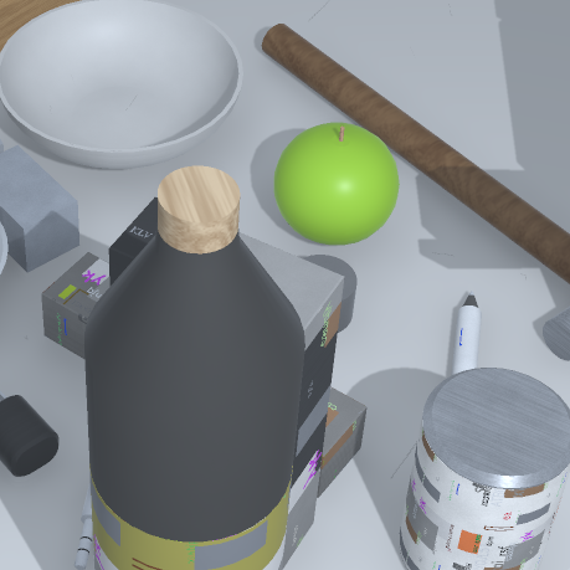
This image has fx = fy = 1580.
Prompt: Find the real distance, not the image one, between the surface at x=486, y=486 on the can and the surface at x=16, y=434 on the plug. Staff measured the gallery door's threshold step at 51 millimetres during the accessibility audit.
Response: 260 millimetres

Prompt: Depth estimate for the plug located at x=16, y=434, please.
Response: 847 millimetres

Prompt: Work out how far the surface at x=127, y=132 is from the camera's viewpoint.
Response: 1057 millimetres

